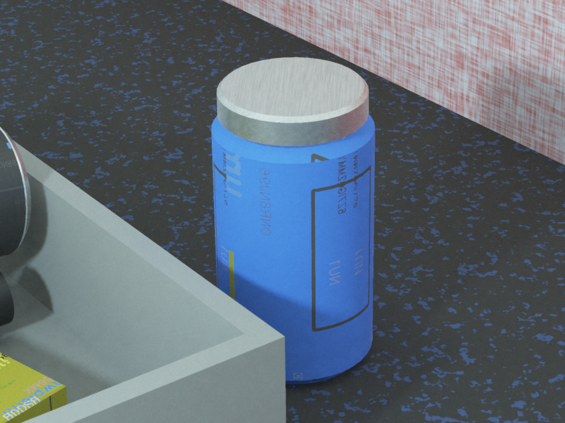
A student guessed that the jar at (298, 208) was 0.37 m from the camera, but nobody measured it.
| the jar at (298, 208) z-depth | 0.77 m |
